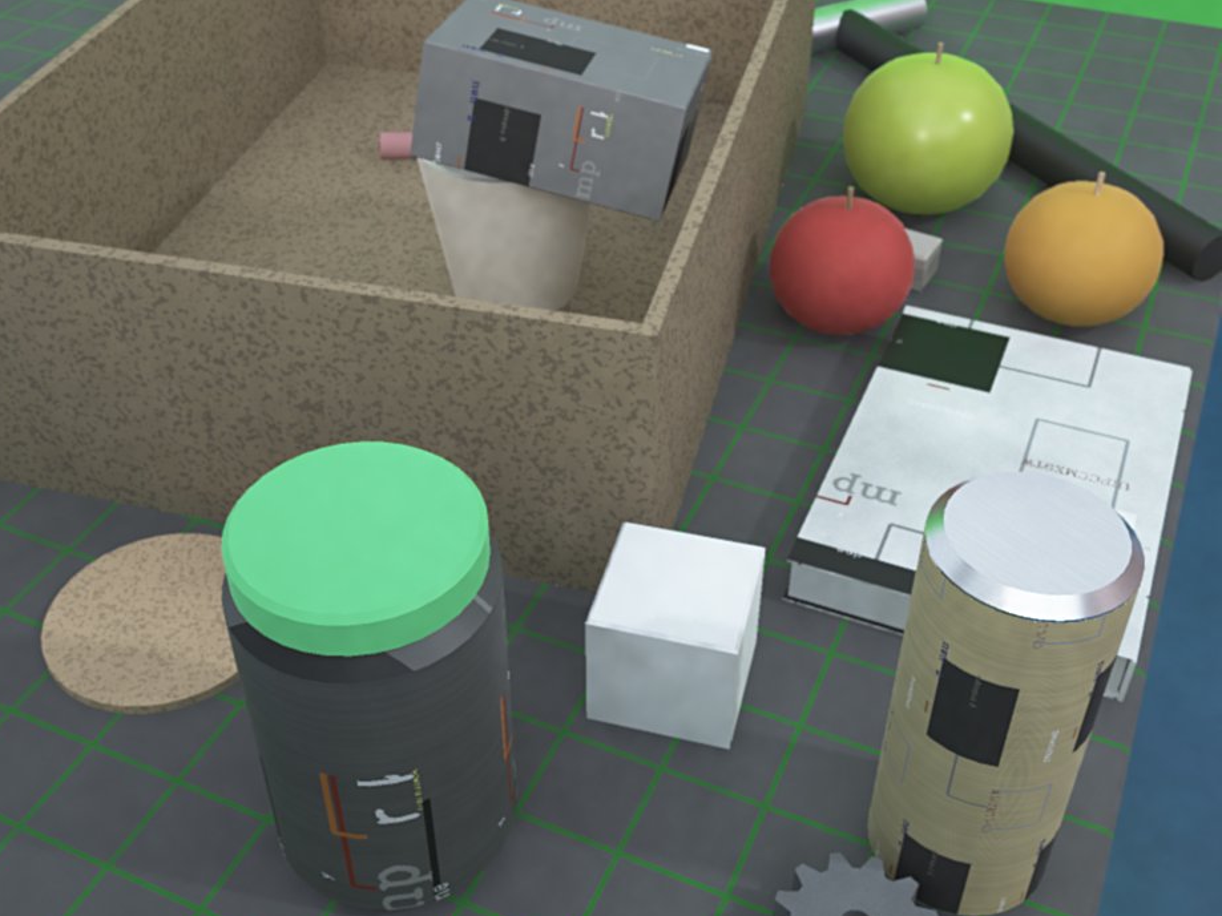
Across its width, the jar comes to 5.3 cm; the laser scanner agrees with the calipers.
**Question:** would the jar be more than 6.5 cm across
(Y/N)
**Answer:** N

